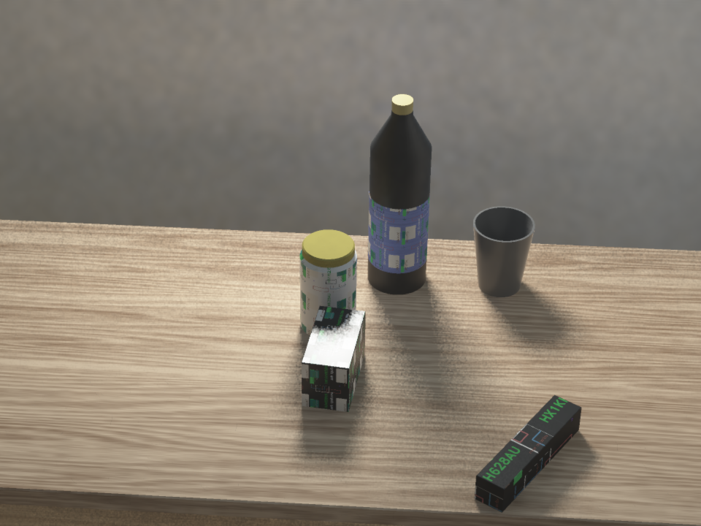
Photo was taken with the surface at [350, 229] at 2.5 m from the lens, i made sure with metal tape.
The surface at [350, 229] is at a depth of 2.5 m.
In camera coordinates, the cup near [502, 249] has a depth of 2.09 m.
